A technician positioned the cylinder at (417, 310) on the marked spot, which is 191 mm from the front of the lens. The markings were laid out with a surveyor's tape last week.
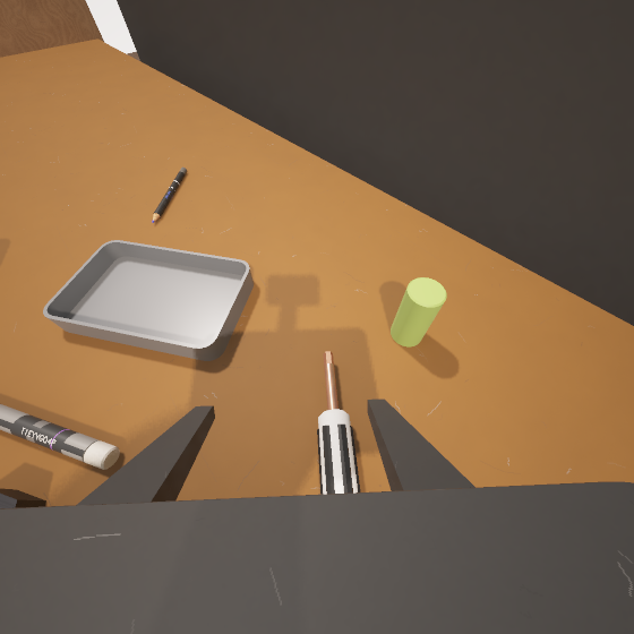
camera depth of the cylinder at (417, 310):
191 mm
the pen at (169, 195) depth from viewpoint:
338 mm
